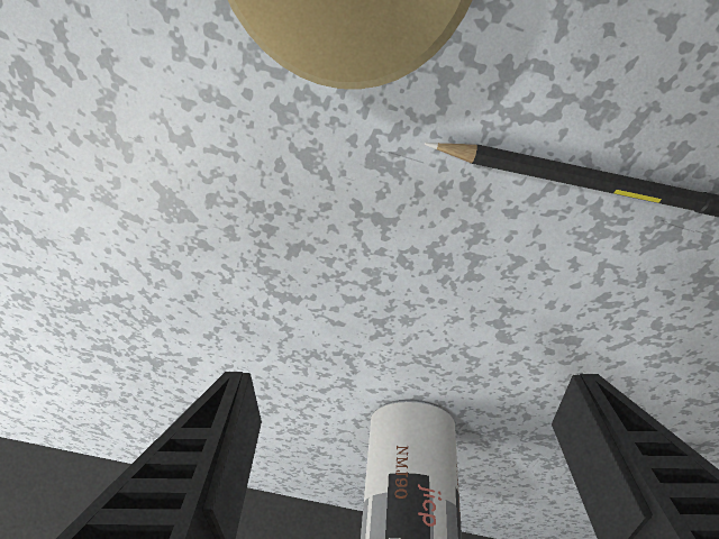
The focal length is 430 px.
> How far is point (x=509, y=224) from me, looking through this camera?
229 millimetres
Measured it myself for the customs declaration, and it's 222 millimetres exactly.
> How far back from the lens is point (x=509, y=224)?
222 millimetres
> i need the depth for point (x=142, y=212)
242 millimetres
